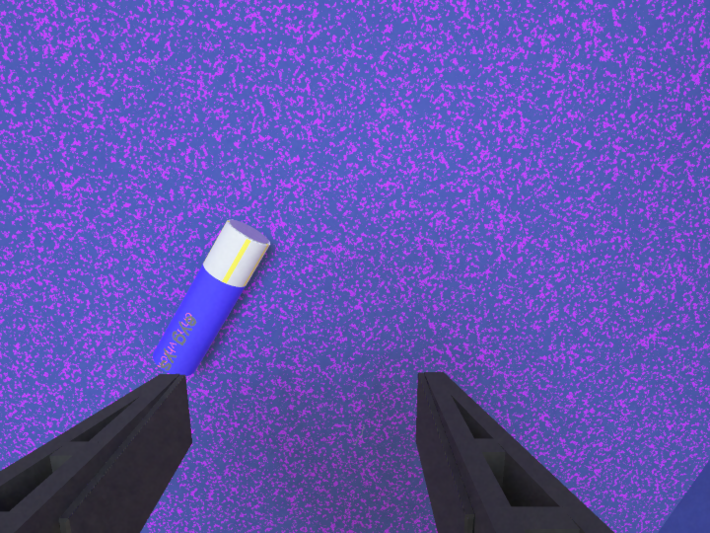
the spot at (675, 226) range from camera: 134 mm
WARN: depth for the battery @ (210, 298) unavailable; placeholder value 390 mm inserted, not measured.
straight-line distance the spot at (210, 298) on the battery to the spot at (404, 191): 67 mm
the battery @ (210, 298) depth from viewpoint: 123 mm
